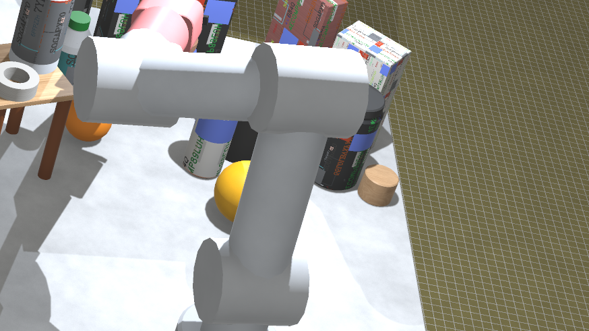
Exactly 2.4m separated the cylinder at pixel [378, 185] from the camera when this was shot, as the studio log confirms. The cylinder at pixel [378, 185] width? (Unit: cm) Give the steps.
Depth ≈ 240.0 cm (your figure)
Edges: (361, 178), (394, 192)
Apparent span = √((394 − 361)² + (192 − 178)²) = 36 px
Focal length ≈ 1770 px
True span = depth × apparent span / focal length = 240.0 × 36 / 1770 = 4.9 cm
